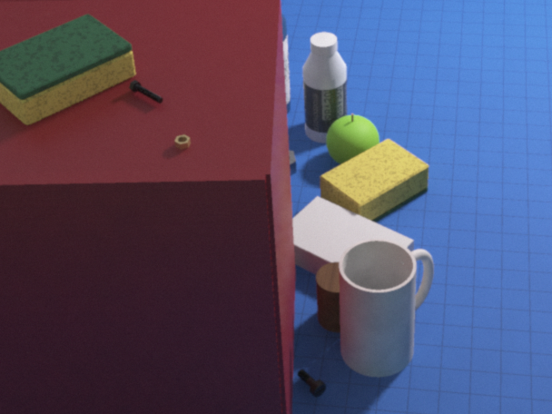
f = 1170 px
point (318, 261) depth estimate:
119 cm
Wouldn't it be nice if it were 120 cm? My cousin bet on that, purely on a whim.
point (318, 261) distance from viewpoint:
119 cm
